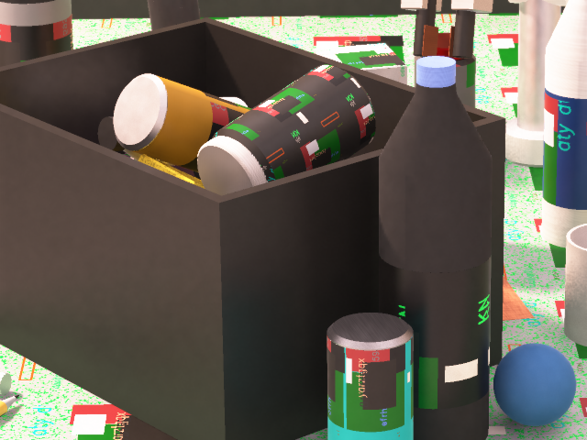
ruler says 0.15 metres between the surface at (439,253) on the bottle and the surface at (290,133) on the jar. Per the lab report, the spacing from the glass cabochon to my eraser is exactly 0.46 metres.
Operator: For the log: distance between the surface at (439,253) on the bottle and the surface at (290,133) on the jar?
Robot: I get 0.15 metres.
